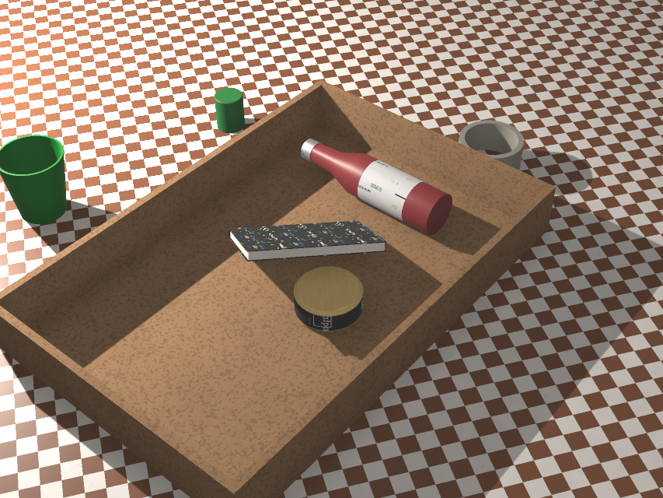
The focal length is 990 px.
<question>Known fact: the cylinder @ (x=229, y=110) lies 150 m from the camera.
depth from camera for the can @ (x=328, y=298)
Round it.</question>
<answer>About 118 centimetres</answer>
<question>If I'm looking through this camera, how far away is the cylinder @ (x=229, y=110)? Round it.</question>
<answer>150 m can't be right. It looks like about 147 centimetres.</answer>
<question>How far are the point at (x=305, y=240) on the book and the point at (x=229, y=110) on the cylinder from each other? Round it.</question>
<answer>About 34 centimetres</answer>
